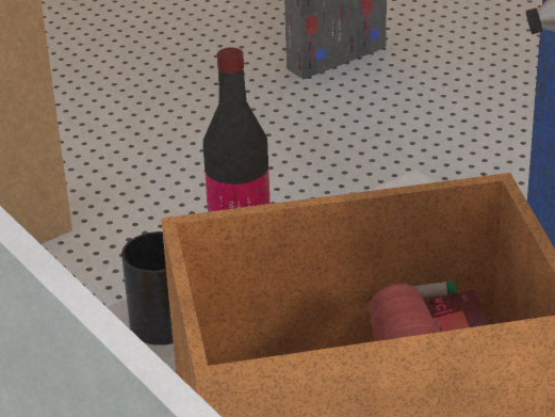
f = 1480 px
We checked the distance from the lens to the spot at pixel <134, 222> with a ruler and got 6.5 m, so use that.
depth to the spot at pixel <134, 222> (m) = 6.5
